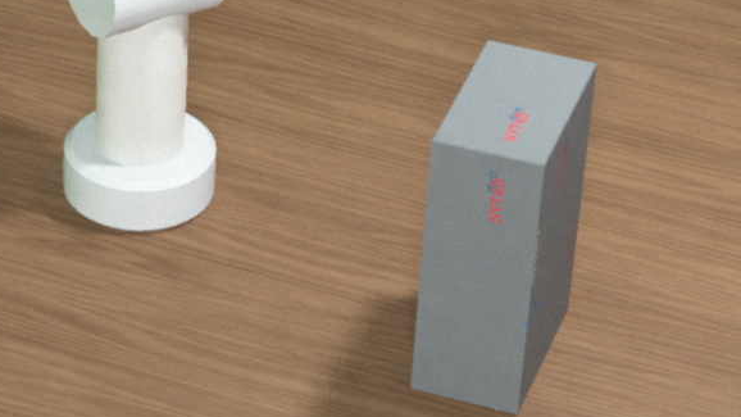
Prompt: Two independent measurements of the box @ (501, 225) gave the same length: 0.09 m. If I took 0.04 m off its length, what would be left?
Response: That comes to 0.05 m.

